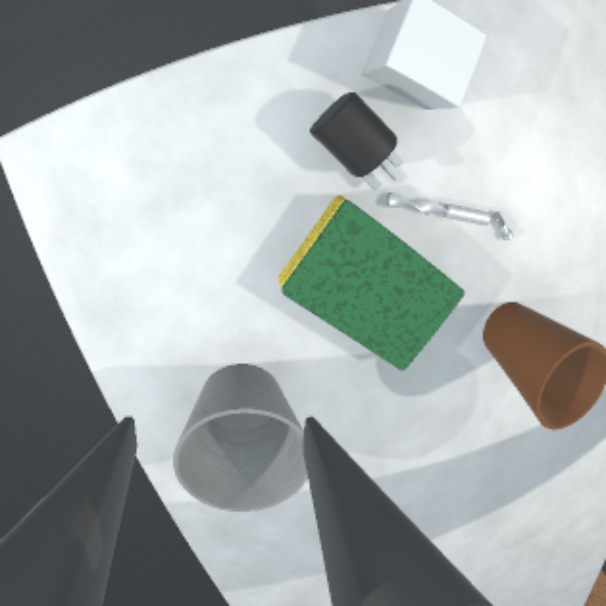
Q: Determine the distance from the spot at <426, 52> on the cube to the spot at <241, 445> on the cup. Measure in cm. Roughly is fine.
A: 31
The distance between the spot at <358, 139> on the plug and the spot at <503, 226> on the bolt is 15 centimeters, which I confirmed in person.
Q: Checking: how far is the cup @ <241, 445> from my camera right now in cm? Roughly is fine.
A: 36
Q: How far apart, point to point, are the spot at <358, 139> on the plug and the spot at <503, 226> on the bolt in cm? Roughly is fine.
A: 15
